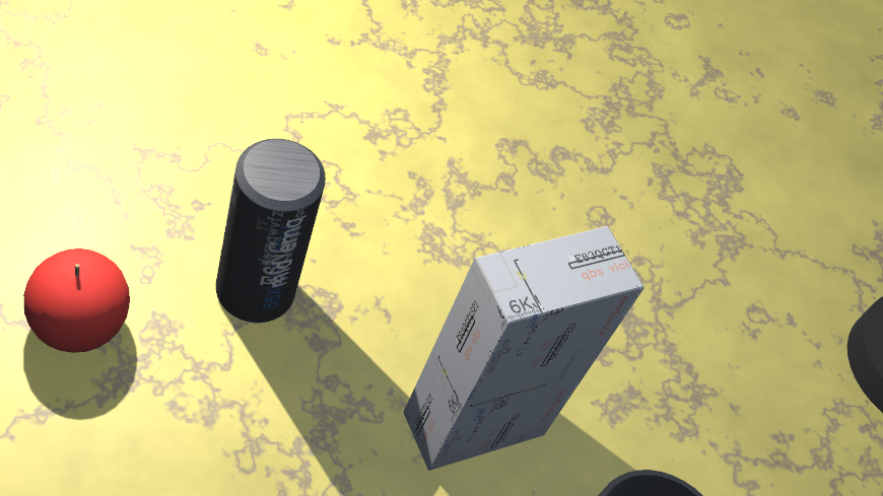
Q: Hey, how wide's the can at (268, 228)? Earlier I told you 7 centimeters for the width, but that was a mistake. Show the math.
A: Depth ≈ 72.3 cm
Edge pixels: (226, 222), (310, 239)
Apparent span = sqrt((310 - 226)^2 + (239 - 222)^2) = 86 px
Focal length ≈ 1210 px
Real span = depth * apparent span / focal length = 72.3 * 86 / 1210 = 5.1 cm
